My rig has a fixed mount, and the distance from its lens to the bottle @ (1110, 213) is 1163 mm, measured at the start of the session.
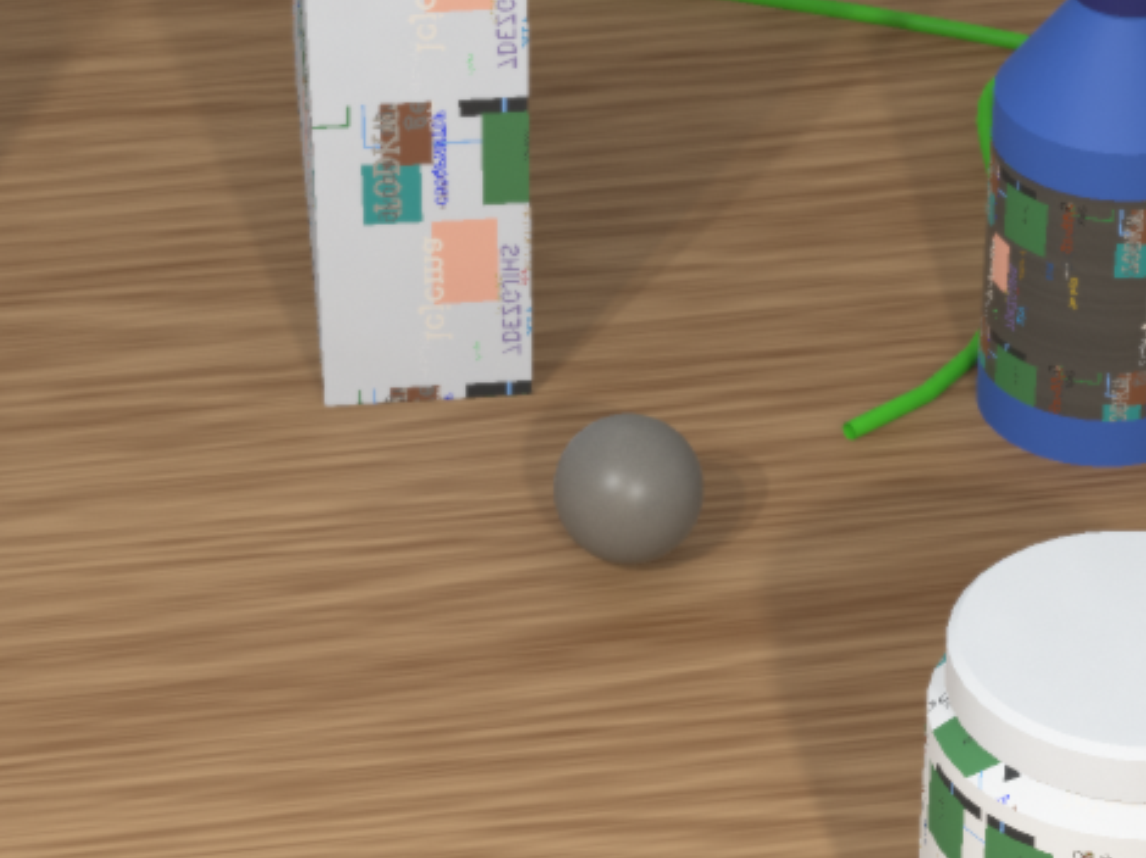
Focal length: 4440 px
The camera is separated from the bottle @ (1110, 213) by 1163 mm.
